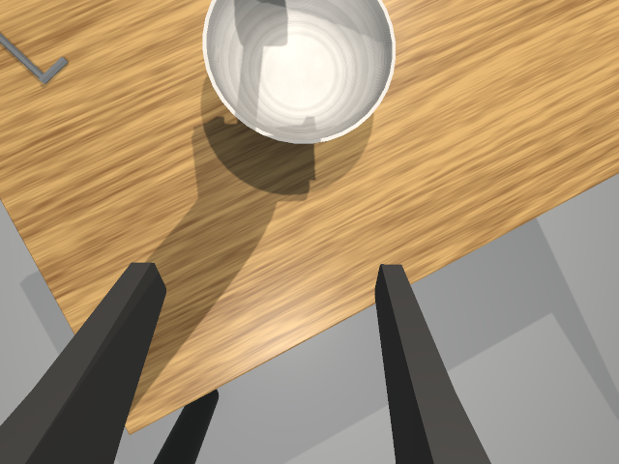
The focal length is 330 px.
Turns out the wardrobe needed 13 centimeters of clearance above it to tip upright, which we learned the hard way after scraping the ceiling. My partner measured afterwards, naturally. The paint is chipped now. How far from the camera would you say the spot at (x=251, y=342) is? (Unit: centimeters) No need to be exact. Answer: 31
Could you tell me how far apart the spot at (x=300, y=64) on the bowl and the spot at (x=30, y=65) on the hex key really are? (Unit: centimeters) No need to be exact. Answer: 23
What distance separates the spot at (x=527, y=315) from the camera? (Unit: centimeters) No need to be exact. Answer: 120
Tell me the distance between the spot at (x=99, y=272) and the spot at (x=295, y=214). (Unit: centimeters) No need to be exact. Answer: 18
